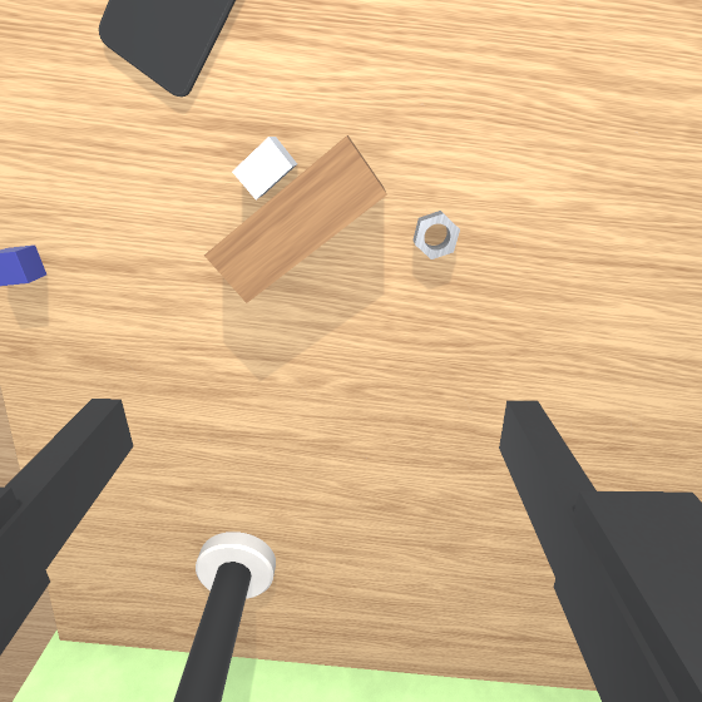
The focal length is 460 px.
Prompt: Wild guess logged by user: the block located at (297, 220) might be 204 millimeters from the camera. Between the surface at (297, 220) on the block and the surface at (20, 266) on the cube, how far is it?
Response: About 235 millimeters.

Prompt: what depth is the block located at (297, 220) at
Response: About 334 millimeters.

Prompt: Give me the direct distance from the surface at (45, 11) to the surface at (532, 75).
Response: About 347 millimeters.

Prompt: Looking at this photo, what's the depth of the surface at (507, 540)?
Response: About 527 millimeters.

